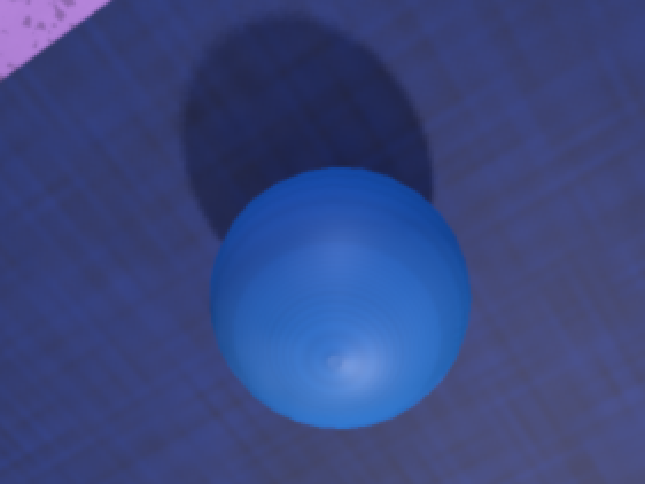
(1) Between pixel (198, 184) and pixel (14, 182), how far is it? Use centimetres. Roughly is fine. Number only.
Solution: 4
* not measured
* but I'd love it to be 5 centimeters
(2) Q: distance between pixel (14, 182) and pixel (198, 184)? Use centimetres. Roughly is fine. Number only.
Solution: 4
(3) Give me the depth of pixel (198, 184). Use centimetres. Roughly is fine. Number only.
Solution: 20
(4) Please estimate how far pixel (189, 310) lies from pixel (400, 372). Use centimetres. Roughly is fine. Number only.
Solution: 8
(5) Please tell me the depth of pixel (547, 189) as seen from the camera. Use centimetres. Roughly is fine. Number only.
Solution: 19
